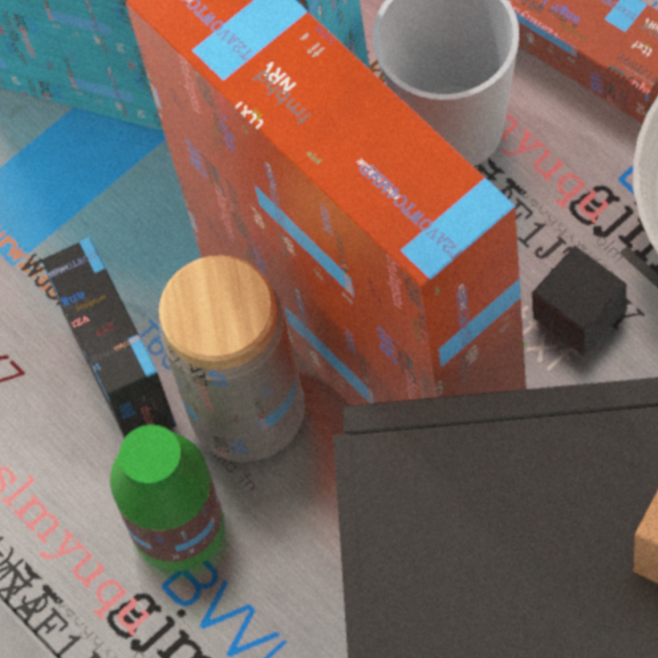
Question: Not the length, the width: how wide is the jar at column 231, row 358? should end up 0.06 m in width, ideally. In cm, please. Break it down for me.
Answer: Distance ≈ 141.6 cm
Edges: (175, 377), (290, 339)
Span in the image = sqrt((290 - 175)^2 + (377 - 339)^2) = 121 px
Focal length ≈ 2890 px
Physical span = distance * span in the image / focal length = 141.6 * 121 / 2890 = 5.9 cm
